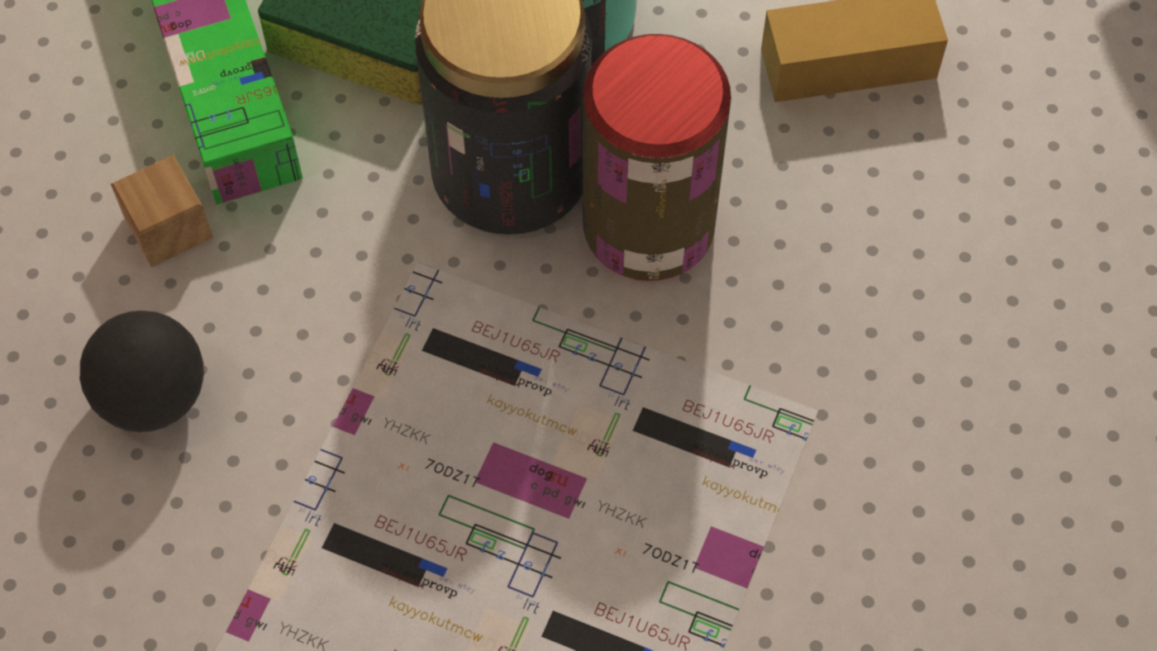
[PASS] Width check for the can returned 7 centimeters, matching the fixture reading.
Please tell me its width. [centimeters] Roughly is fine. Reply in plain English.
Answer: The can measures 7 centimeters across.
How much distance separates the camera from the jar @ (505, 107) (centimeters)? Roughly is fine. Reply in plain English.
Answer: In camera coordinates, the jar @ (505, 107) has a depth of 97 centimeters.
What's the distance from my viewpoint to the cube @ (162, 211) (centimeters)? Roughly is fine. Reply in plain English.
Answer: The cube @ (162, 211) has a depth from the camera of 104 centimeters.
